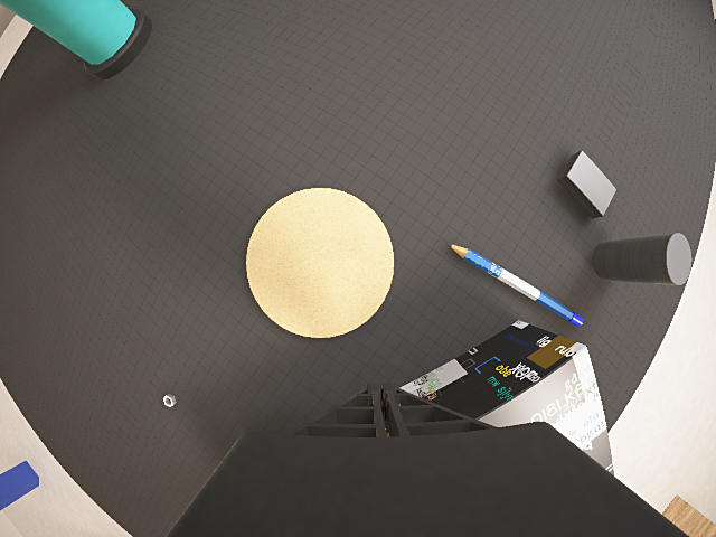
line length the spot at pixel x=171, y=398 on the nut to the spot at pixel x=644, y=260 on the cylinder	37 centimeters.
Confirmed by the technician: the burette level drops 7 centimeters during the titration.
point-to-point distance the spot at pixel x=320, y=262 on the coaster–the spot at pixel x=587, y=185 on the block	21 centimeters.
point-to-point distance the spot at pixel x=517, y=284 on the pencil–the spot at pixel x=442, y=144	11 centimeters.
